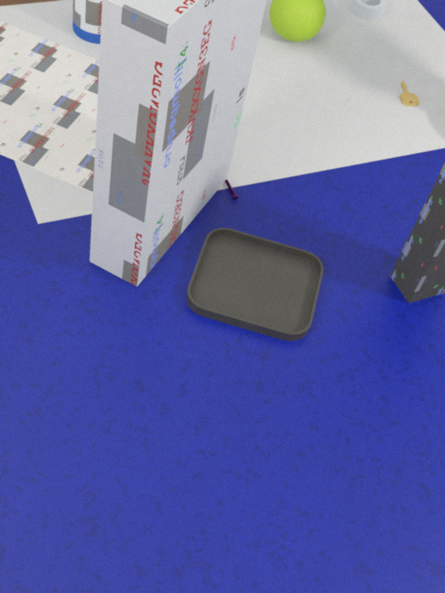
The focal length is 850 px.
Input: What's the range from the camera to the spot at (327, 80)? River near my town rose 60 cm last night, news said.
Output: ~111.1 cm
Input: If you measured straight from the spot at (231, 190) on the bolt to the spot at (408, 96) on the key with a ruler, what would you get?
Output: ~31.8 cm
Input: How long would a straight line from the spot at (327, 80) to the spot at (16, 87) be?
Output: ~39.9 cm
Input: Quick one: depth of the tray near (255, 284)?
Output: ~87.2 cm
